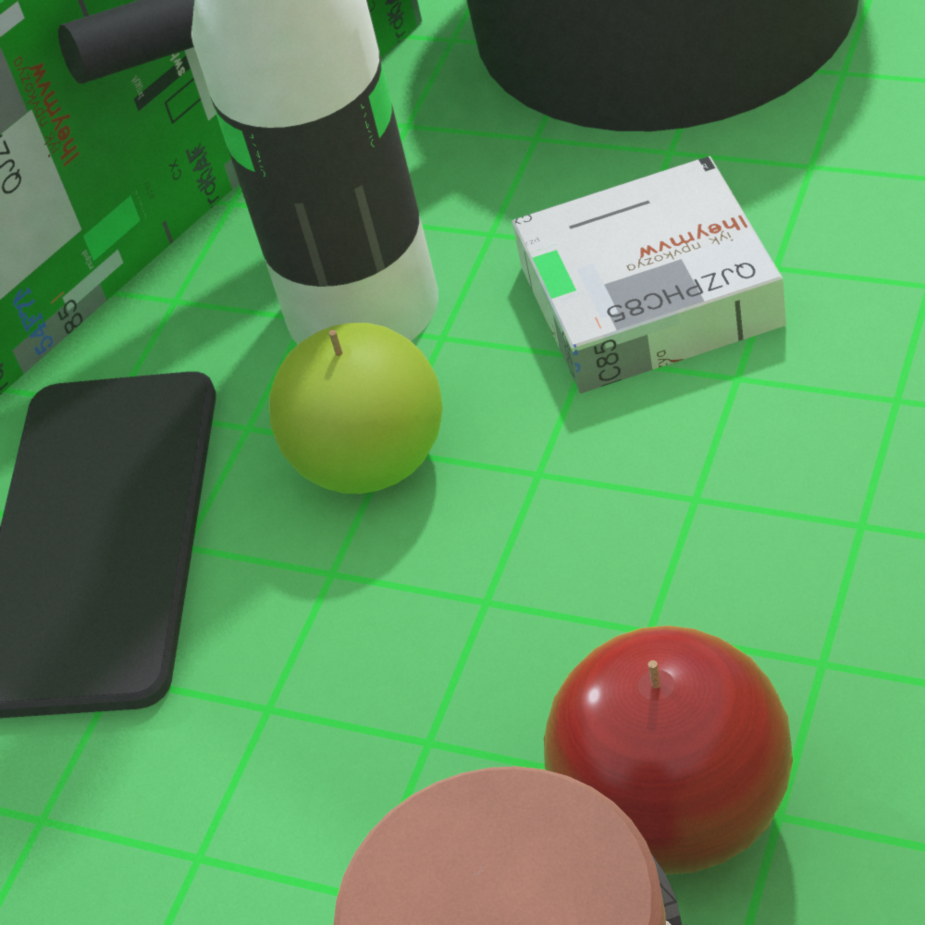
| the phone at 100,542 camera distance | 73 cm |
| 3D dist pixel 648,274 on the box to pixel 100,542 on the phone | 22 cm |
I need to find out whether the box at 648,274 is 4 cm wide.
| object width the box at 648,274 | 8 cm |
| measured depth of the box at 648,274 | 74 cm |
